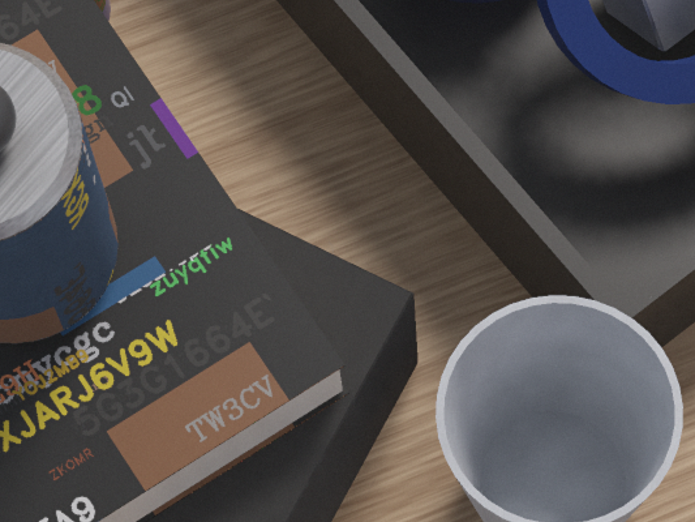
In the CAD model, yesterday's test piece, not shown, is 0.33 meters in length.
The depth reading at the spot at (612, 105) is 1.2 meters.
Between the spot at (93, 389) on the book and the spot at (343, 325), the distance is 0.1 meters.
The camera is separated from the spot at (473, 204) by 1.16 meters.
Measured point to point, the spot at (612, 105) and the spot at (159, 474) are 0.28 meters apart.
